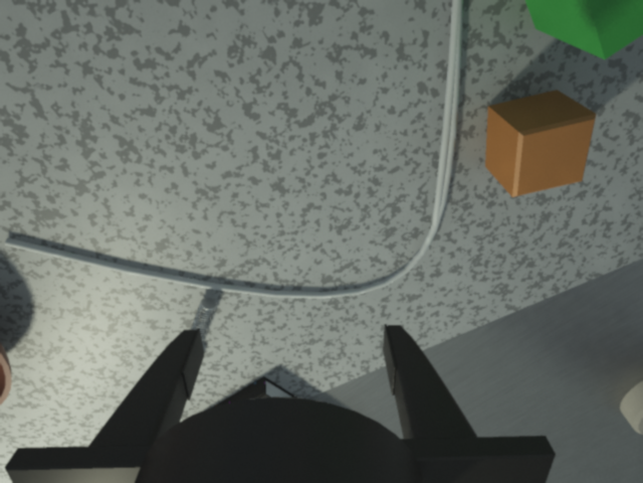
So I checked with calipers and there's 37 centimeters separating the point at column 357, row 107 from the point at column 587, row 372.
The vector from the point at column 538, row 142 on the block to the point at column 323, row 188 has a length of 12 centimeters.
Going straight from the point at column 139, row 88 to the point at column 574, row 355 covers 42 centimeters.
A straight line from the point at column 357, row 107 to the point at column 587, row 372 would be 37 centimeters long.
